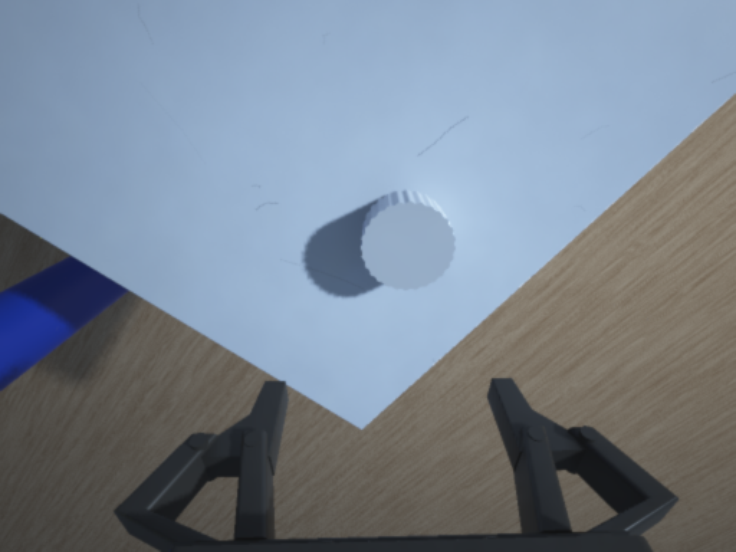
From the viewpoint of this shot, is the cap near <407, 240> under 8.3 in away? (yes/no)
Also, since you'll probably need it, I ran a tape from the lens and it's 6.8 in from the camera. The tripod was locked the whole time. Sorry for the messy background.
yes
